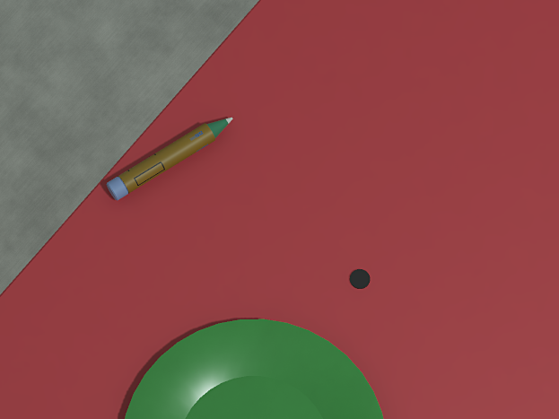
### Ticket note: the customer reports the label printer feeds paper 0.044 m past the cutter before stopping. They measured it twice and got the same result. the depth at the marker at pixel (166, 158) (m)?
Maybe 2.02 m.

